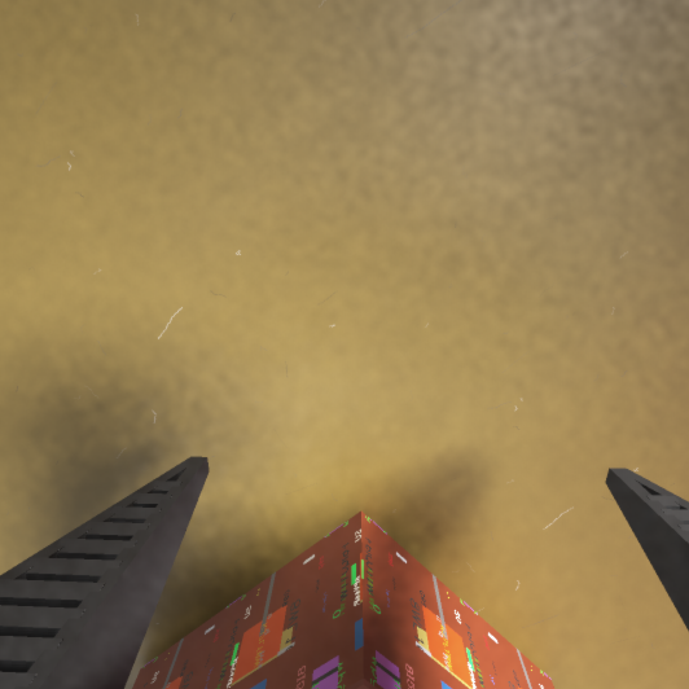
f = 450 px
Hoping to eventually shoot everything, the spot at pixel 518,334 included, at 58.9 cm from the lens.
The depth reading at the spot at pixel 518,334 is 13.8 cm.
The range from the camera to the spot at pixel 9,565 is 17.9 cm.
